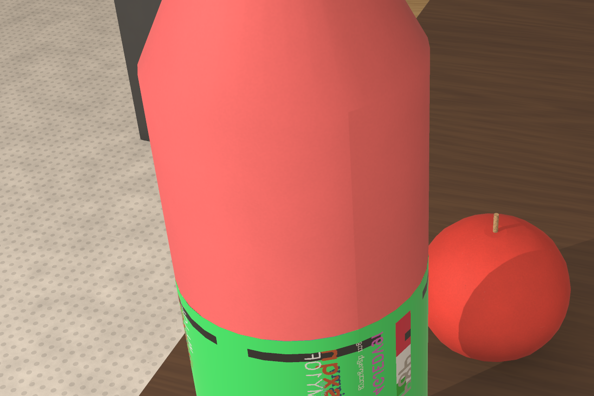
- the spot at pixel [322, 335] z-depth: 12 in
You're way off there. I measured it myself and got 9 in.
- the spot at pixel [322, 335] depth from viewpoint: 9 in
